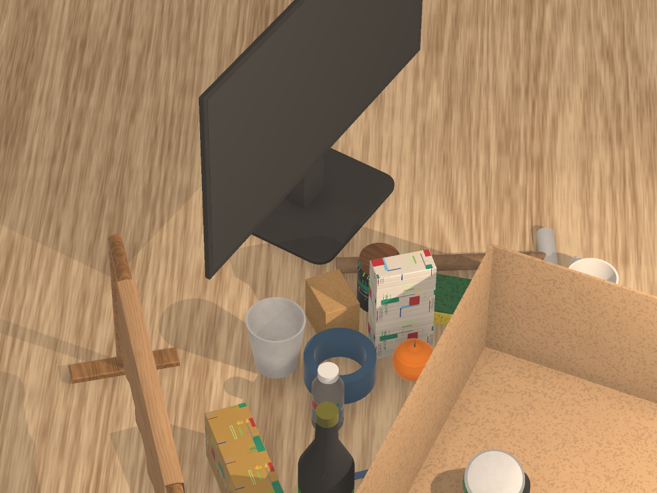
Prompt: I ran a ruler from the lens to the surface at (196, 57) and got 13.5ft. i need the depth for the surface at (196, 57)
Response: 13.5ft

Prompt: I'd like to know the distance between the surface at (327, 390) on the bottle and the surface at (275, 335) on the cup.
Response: 0.6ft

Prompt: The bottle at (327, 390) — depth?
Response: 11.7ft

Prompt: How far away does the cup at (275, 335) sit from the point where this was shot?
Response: 12.1ft

